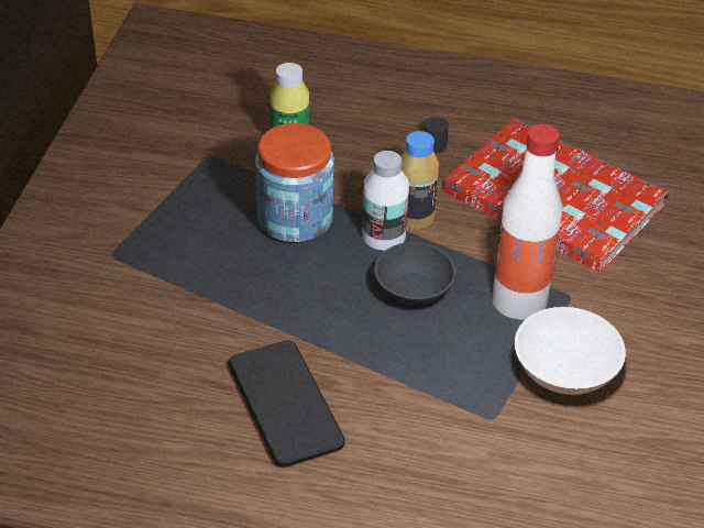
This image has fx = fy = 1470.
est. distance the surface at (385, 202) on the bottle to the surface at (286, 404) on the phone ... 0.26 metres.
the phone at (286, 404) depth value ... 1.47 metres.
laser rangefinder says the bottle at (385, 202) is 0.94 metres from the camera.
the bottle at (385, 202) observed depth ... 0.94 metres.
